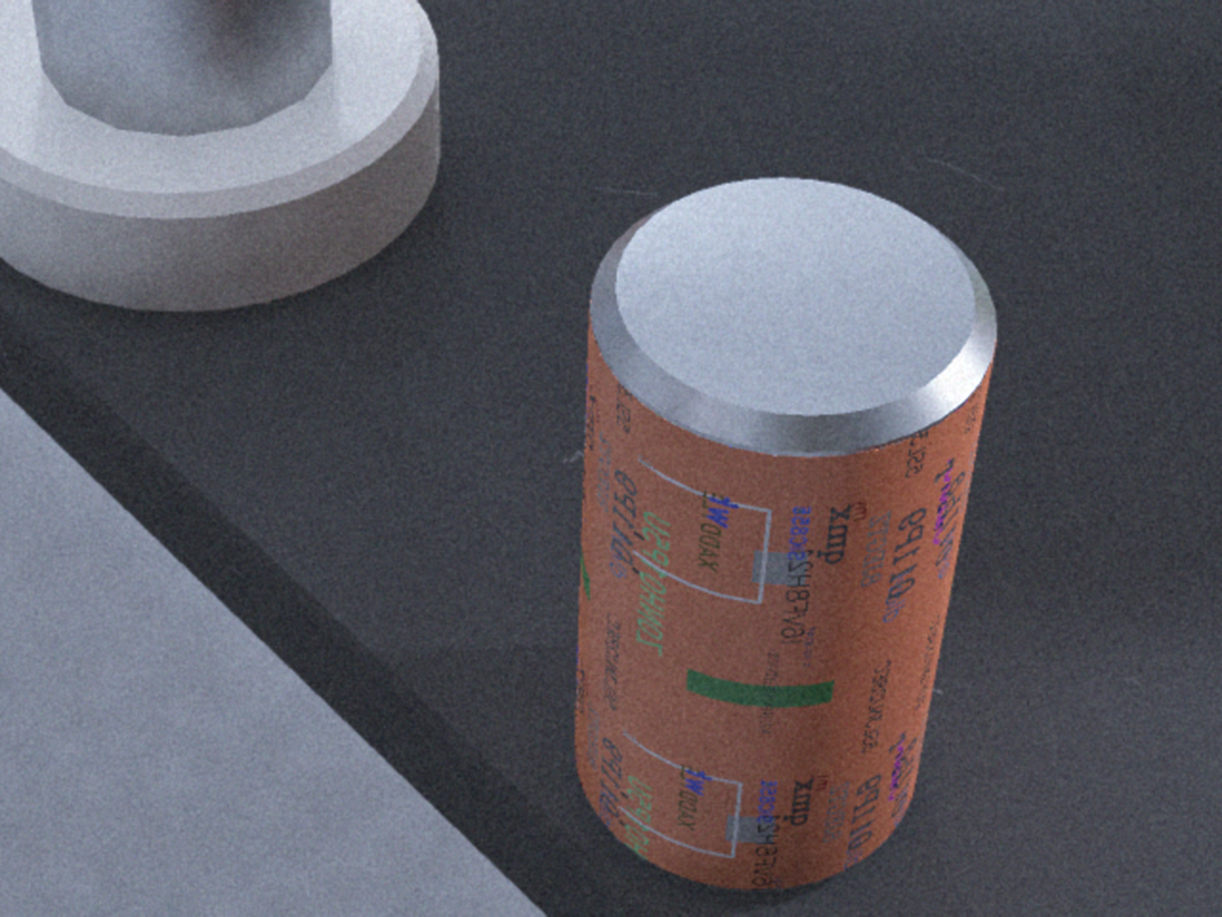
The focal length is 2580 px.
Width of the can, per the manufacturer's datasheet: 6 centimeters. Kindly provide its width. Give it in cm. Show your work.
Physical span ≈ 6.0 cm (given)
There's nothing to calculate: the width is 6.0 cm.
